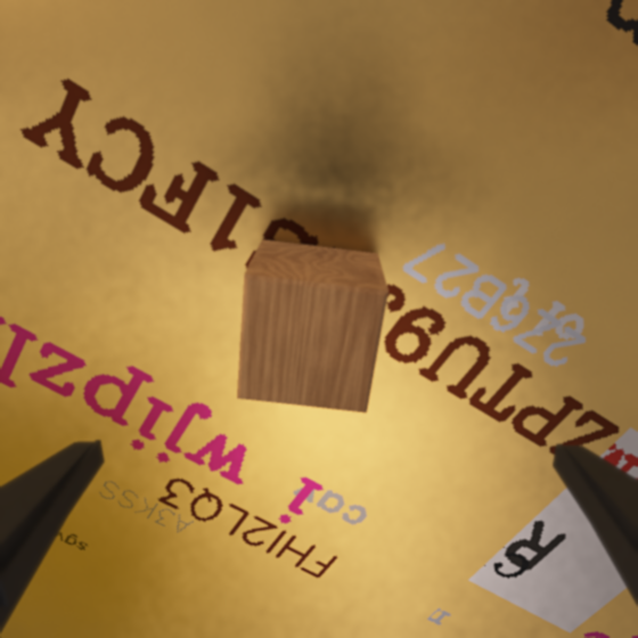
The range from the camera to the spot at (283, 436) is 8 inches.
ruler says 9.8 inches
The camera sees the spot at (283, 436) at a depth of 9.8 inches.
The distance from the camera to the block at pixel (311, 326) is 6.8 inches.
